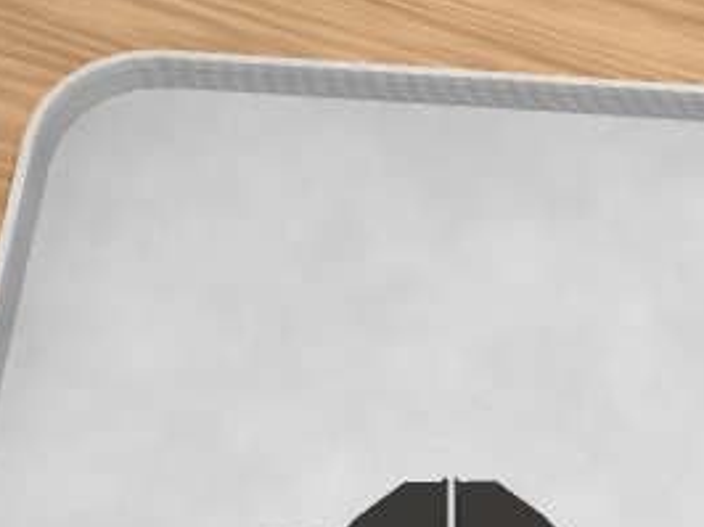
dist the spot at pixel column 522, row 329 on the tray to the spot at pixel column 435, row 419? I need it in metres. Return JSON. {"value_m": 0.032}
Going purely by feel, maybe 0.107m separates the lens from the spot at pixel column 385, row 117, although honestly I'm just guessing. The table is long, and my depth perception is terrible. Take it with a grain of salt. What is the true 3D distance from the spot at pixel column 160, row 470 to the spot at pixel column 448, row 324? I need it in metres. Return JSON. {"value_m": 0.074}
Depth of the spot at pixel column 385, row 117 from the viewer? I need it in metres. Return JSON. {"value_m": 0.272}
